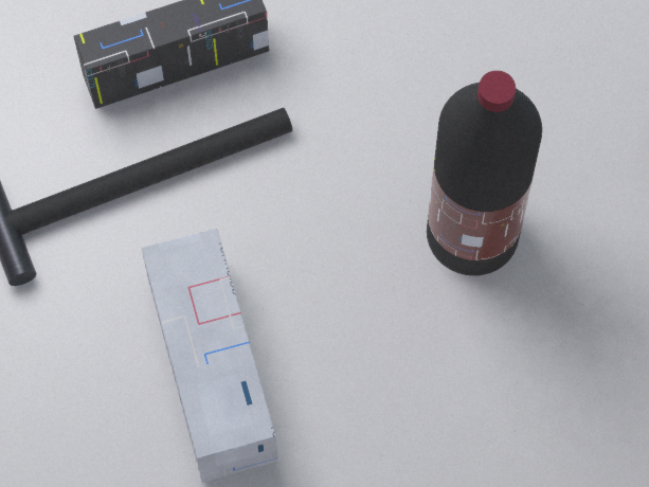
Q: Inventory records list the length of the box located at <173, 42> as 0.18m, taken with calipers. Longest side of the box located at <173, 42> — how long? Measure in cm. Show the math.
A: Physical span = 18.0 cm, as given
No estimate is needed, so the answer is 18.0 cm.
